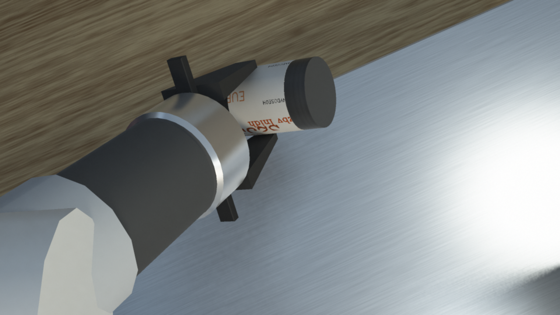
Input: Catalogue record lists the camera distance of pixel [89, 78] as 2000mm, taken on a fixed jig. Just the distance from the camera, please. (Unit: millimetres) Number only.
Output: 2000
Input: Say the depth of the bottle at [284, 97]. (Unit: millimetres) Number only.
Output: 589
